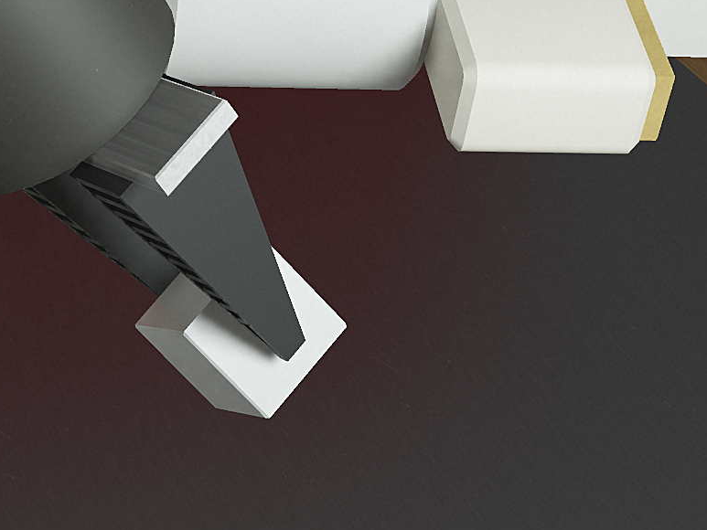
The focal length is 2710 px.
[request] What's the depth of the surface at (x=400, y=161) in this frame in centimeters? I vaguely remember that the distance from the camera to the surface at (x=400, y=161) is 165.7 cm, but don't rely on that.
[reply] 131.5 cm
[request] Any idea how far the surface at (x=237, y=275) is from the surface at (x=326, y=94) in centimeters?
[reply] 77.2 cm
